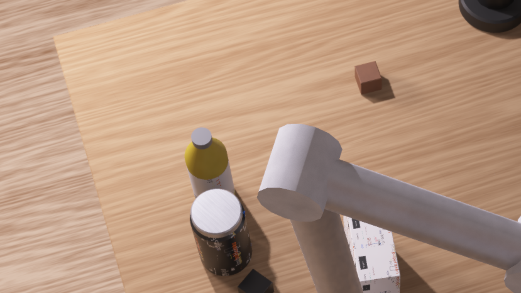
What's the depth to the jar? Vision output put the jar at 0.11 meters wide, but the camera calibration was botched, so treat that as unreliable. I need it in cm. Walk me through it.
Real size ≈ 7.9 cm
Edges: (194, 237), (247, 227)
Size in pixels = √((247 − 194)² + (237 − 227)²) = 54 px
Focal length ≈ 1340 px
Distance = focal length × real size ÷ size in pixels = 1340 × 7.9 ÷ 54 = 196.0 cm
